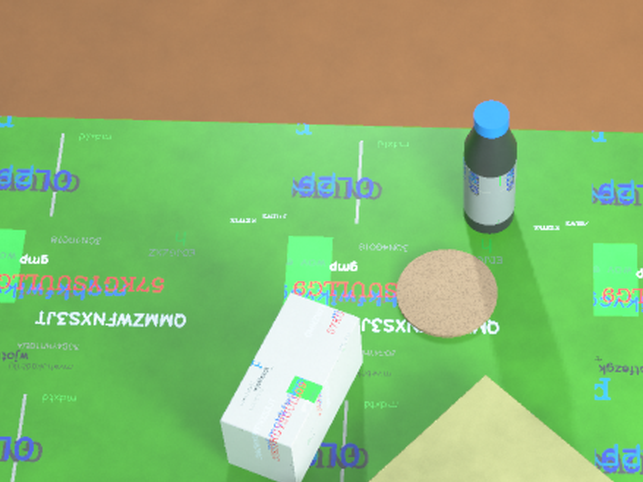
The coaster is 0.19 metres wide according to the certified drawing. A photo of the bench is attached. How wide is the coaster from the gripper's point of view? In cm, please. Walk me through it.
True size = 19.0 cm (your figure)
So the width is 19.0 cm.
